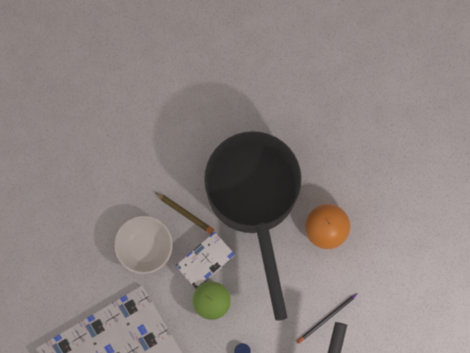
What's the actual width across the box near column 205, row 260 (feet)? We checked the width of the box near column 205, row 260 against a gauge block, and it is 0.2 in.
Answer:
About 0.2 ft, going by the photo. Is 0.2 in a typo?
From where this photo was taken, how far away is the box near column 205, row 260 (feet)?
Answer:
7.5 ft
